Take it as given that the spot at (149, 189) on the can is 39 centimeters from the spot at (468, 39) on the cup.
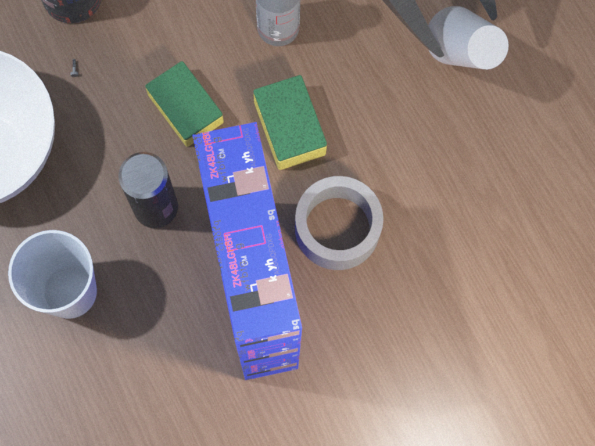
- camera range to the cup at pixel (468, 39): 127.5 centimeters
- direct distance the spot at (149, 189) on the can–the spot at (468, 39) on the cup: 39 centimeters
